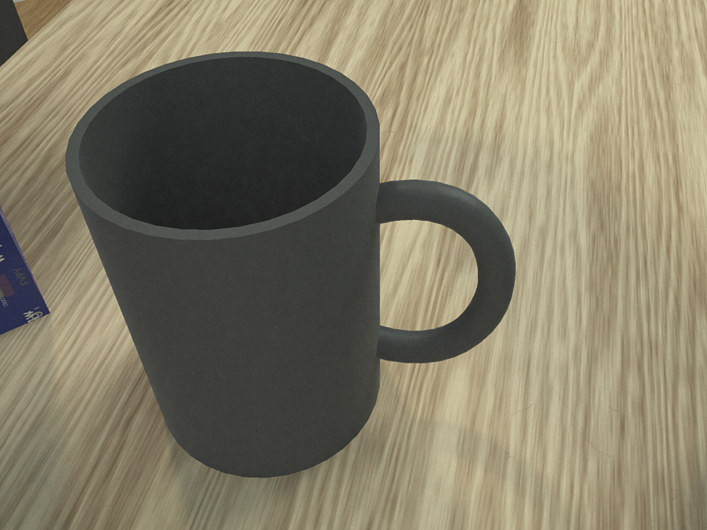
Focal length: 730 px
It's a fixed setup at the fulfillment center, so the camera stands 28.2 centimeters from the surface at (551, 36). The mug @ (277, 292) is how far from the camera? 11.6 centimeters.
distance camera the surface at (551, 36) 28.2 centimeters.
